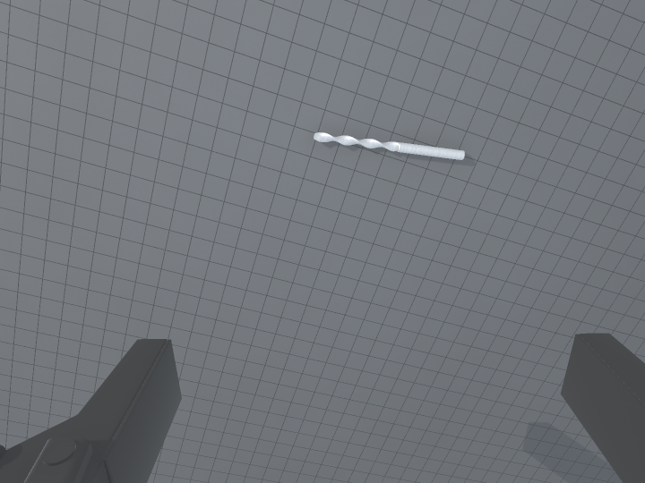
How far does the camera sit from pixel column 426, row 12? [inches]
roughly 6.1 inches
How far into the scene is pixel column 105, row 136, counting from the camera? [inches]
roughly 6.5 inches
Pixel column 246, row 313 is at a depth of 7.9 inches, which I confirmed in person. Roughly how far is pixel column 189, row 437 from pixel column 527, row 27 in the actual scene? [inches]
roughly 9.5 inches
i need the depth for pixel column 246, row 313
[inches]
7.9 inches
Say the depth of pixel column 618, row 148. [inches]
roughly 7.1 inches
